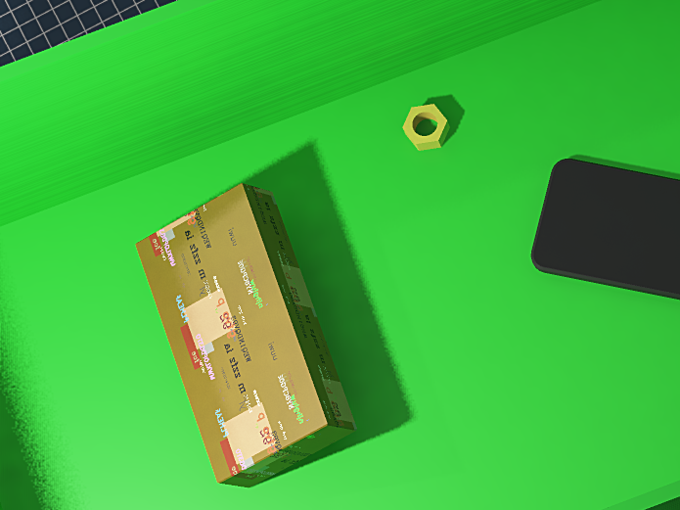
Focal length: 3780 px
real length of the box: 0.6 feet.
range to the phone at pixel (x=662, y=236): 8 feet.
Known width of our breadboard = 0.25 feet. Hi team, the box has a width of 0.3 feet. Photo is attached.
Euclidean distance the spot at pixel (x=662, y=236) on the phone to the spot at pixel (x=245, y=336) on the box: 0.9 feet.
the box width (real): 0.3 feet.
